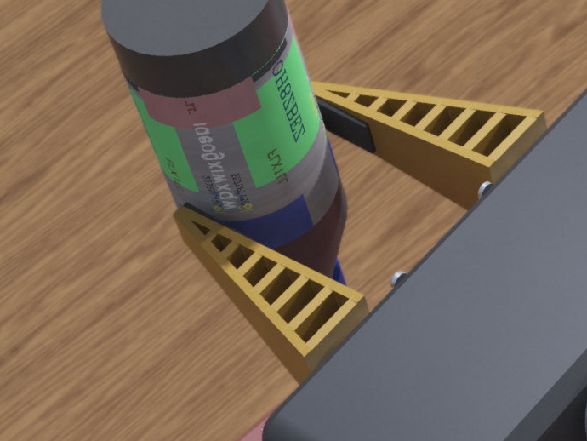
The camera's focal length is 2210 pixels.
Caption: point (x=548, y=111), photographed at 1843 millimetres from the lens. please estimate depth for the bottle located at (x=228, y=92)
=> Roughly 491 millimetres.
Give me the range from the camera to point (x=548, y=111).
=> 1843 millimetres.
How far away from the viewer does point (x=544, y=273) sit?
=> Roughly 471 millimetres.
